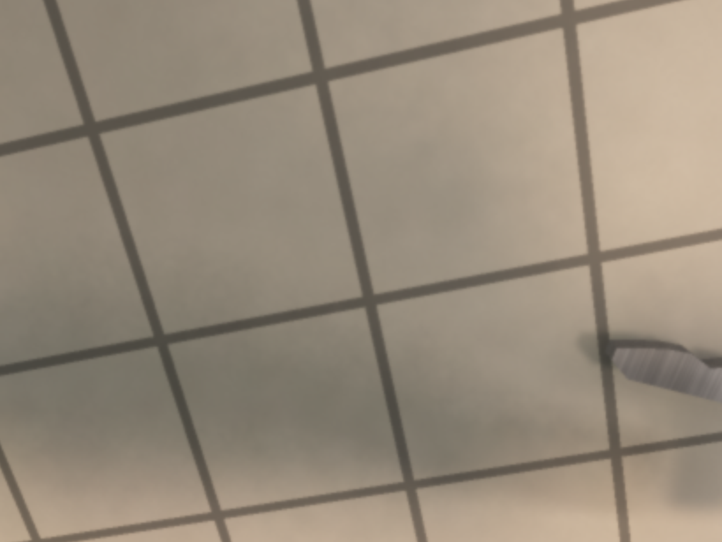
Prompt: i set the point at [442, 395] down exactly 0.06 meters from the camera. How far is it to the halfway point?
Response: 0.03 meters

